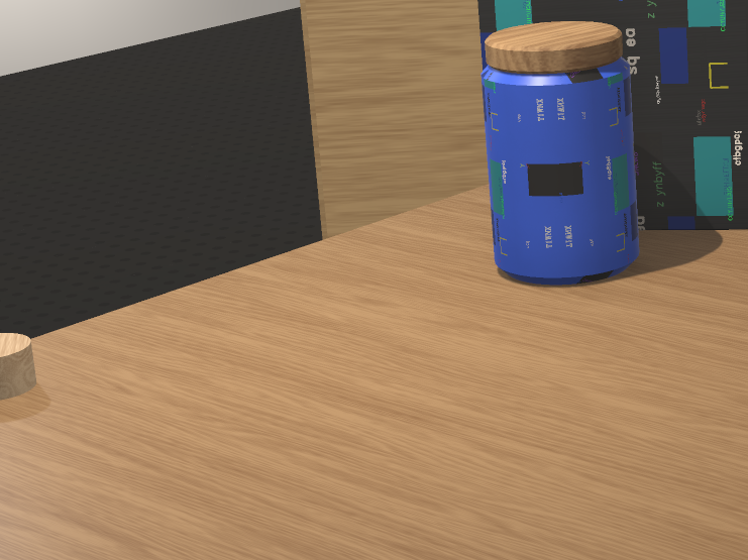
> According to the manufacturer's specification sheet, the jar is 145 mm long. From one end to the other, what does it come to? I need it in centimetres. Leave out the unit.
14.5
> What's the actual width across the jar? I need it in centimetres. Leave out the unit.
8
